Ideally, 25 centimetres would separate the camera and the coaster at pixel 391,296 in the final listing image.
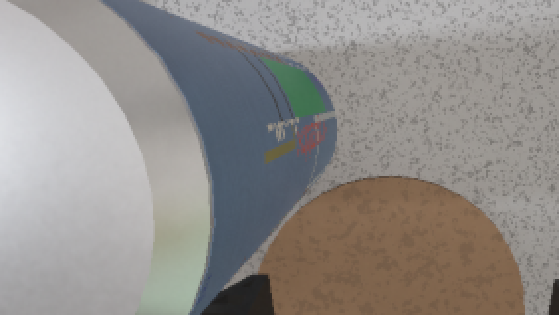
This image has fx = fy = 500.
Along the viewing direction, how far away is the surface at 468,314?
About 17.5 centimetres.
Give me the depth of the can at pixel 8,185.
About 5.6 centimetres.
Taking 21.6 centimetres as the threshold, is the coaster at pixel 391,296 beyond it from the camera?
No.
